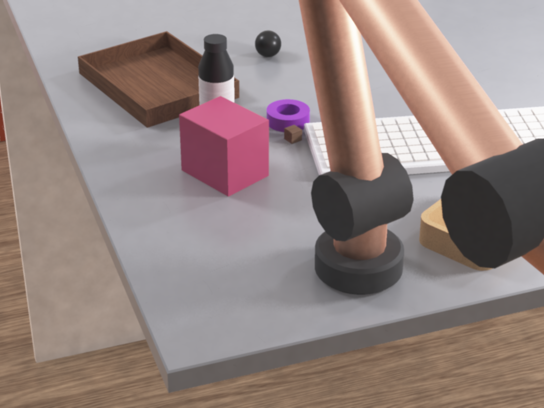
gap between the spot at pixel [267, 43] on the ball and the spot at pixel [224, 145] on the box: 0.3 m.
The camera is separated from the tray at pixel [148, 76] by 1.4 m.
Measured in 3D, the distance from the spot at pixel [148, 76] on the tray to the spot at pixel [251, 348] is 0.5 m.
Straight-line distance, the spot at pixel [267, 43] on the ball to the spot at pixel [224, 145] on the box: 0.3 m.
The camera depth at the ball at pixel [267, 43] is 1.5 m.
